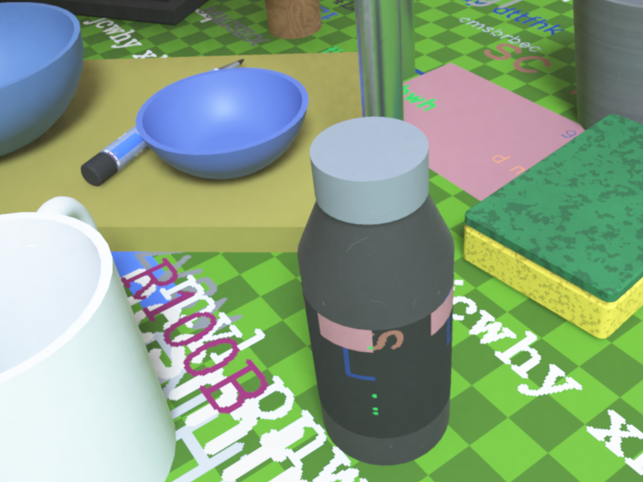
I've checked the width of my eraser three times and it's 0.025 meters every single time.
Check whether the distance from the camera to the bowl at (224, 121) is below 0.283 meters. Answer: No.
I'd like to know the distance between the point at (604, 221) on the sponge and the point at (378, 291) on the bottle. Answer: About 0.133 meters.
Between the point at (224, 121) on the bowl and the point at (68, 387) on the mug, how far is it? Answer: About 0.211 meters.
